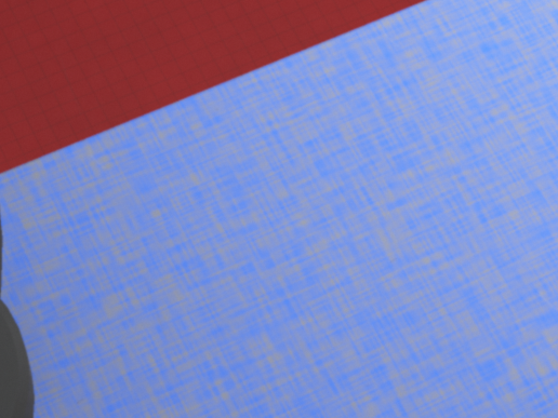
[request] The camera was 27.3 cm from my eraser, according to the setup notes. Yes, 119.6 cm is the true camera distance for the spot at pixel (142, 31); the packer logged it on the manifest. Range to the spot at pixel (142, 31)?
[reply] 119.6 cm
